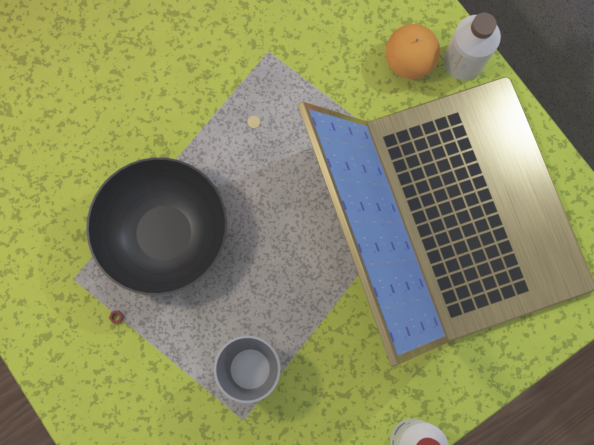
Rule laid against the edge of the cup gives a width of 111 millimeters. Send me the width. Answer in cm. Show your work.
True size: about 11.1 cm (from the question)
No estimate is needed, so the answer is 11.1 cm.
